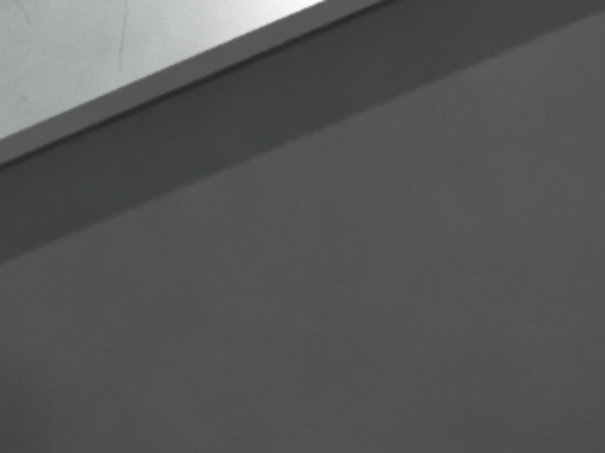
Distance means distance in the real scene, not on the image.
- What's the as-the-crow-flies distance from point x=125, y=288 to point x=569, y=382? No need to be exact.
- around 5 inches
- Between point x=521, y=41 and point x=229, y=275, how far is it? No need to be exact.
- around 4 inches
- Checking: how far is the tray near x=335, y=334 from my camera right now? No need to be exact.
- around 11 inches
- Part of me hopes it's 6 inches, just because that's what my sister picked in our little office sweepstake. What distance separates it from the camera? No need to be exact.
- around 11 inches
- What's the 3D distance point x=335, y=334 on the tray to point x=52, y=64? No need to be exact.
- around 4 inches
